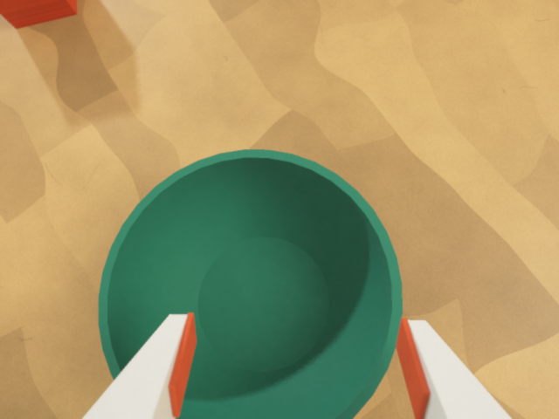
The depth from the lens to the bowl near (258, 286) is 175 mm.
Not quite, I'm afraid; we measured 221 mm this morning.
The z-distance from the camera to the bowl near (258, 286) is 221 mm.
